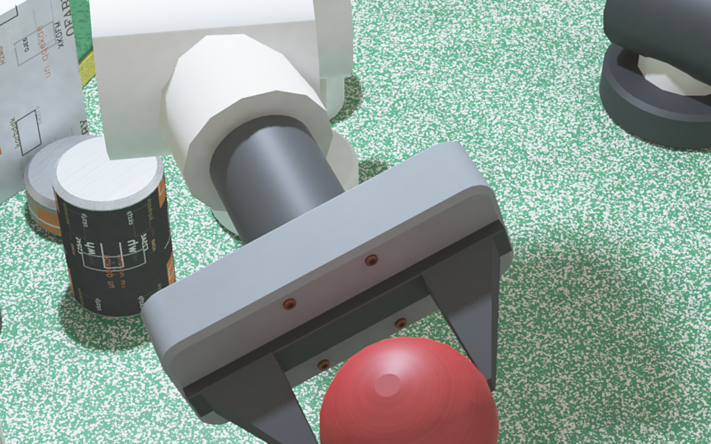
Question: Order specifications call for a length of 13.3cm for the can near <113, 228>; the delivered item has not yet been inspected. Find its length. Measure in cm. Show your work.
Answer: Depth ≈ 101.4 cm
Opposite edges: (101, 137), (131, 316)
Size in pixels = √((131 − 101)² + (316 − 137)²) = 181 px
Focal length ≈ 1480 px
True size = depth × size in pixels / focal length = 101.4 × 181 / 1480 = 12.4 cm
